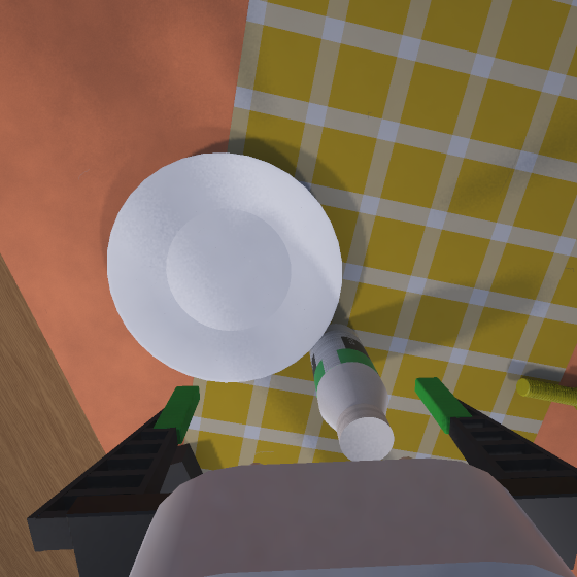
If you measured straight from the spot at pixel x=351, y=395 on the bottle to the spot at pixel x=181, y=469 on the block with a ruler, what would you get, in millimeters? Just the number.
194
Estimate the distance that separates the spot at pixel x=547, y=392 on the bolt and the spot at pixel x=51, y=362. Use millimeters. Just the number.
1281
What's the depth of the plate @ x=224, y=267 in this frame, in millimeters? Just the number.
289
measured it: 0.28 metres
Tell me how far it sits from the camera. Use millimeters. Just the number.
280
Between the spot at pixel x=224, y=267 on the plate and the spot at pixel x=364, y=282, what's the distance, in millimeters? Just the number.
114
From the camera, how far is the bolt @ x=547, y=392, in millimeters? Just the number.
297
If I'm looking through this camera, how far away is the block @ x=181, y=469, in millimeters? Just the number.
305
